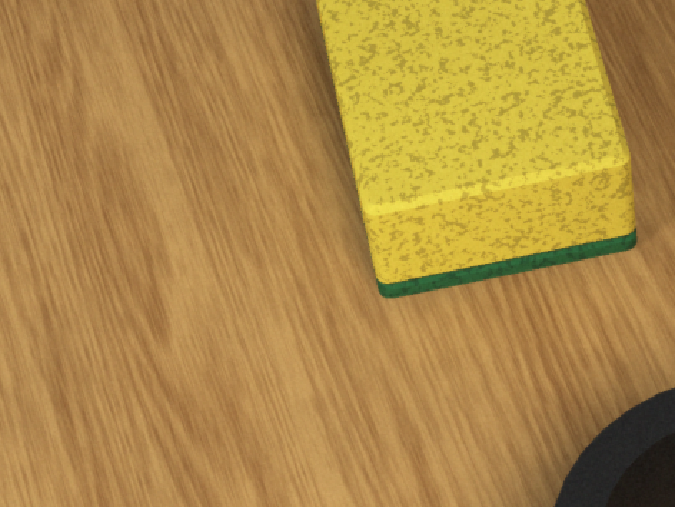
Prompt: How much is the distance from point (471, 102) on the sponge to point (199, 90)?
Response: 0.105 m

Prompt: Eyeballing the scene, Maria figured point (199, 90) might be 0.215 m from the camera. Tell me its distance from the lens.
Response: 0.938 m

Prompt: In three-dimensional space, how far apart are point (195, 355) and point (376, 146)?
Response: 0.078 m

